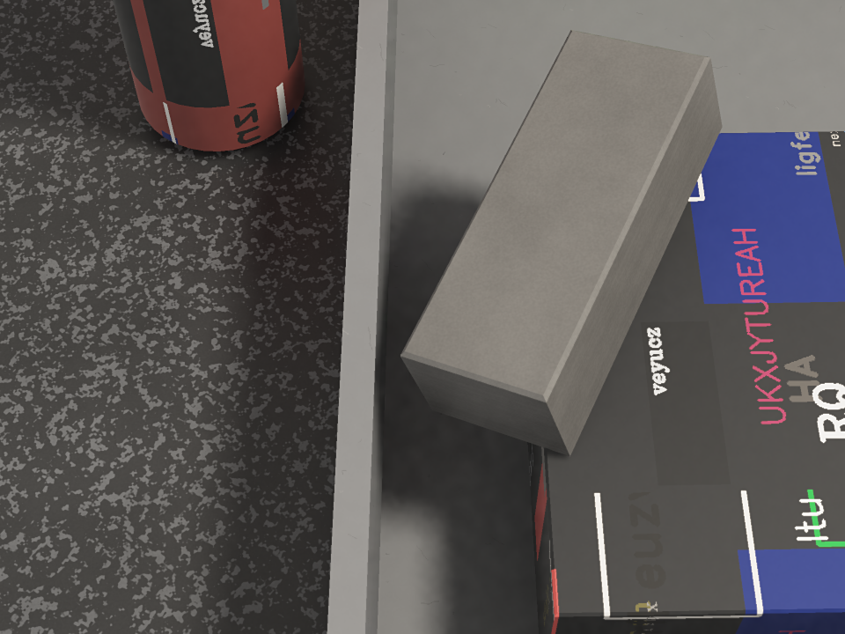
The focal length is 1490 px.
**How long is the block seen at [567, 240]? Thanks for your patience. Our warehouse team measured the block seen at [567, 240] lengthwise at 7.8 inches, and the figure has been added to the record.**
7.8 inches

